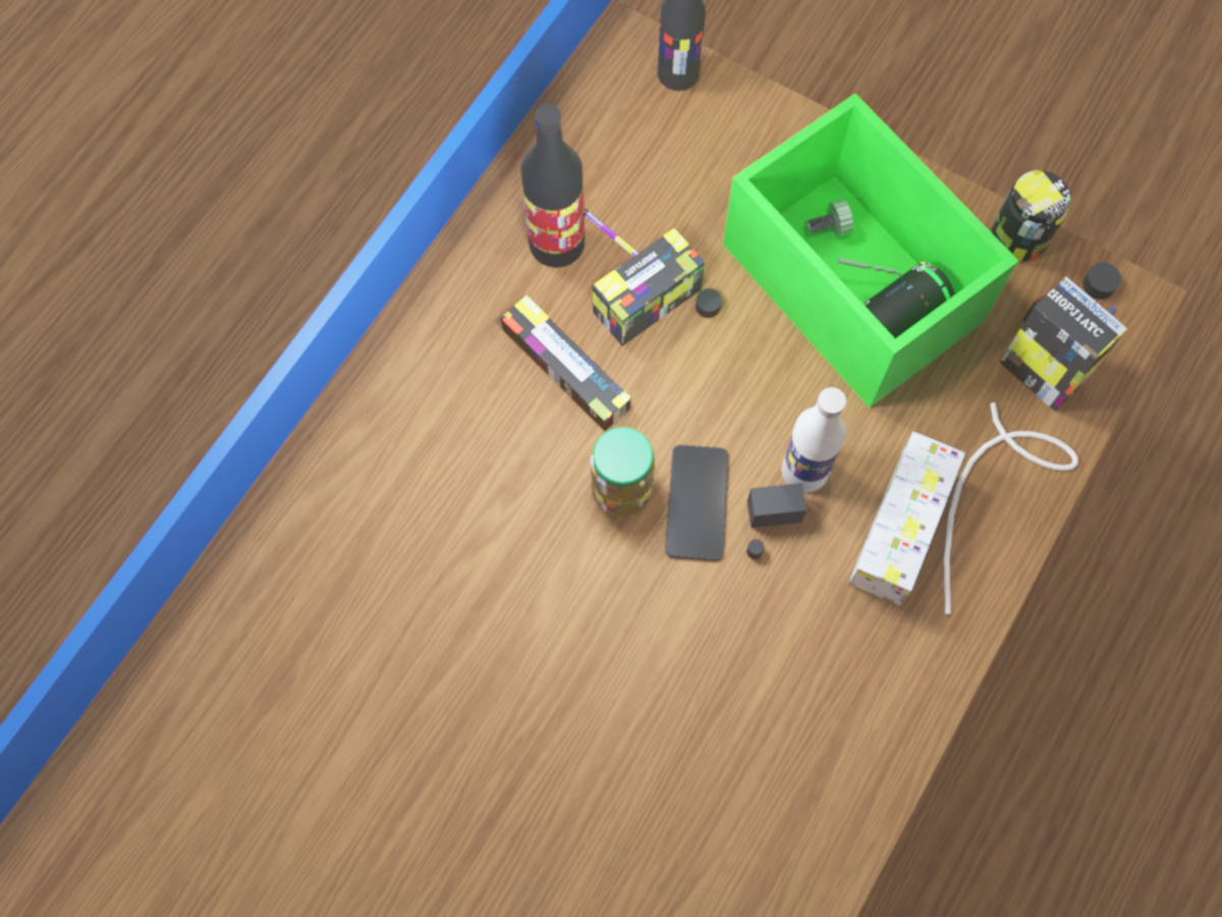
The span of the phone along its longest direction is 0.15 m.
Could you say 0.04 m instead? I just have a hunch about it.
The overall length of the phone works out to 0.15 m.
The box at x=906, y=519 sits 1.7 m from the camera.
